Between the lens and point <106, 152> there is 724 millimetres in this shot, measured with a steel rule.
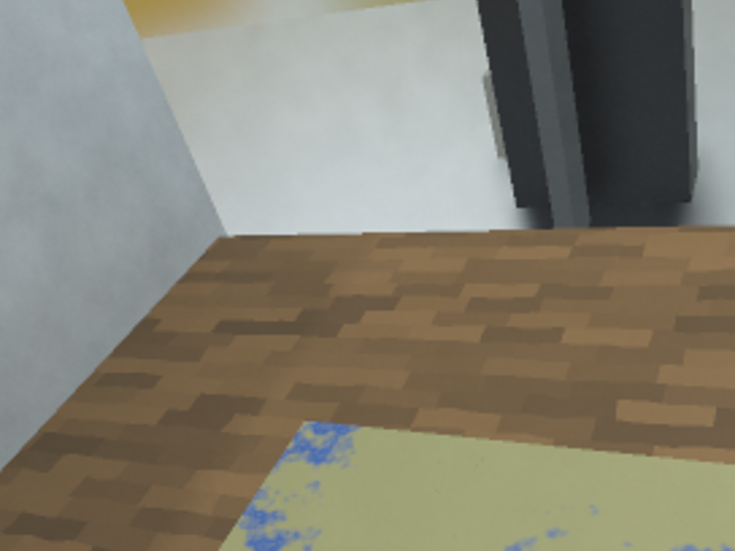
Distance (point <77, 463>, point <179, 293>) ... 209 millimetres
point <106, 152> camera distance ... 724 millimetres
